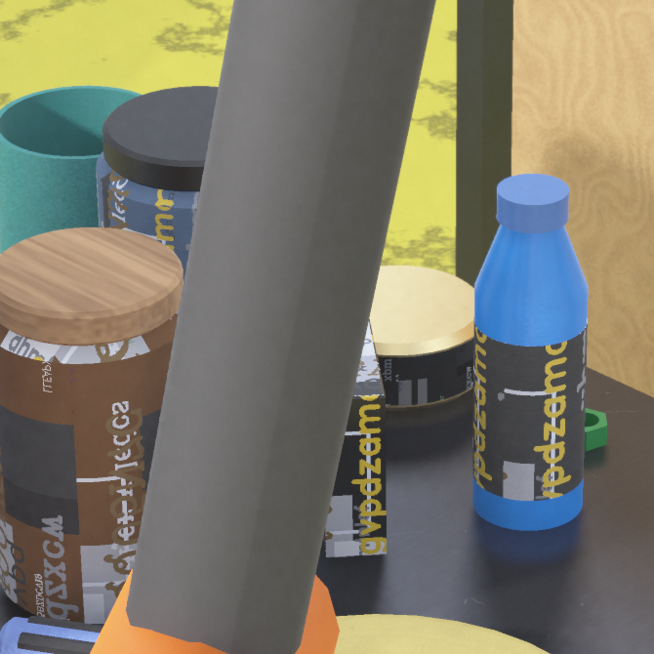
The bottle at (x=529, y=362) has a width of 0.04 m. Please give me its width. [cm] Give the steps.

True size = 4.0 cm (as stated)
Answer: 4.0 cm
